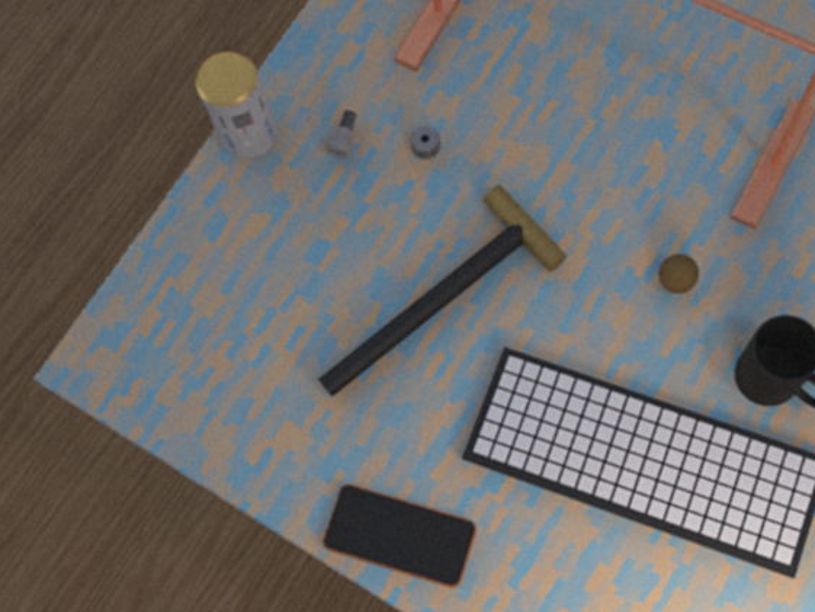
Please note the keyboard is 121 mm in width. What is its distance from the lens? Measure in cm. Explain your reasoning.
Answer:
True size = 12.1 cm (as stated)
Edges: (627, 518), (667, 403)
Size in pixels = √((667 - 627)² + (518 - 403)²) = 122 px
Focal length ≈ 1160 px
Depth = focal length × true size / size in pixels = 1160 × 12.1 / 122 = 115.0 cm
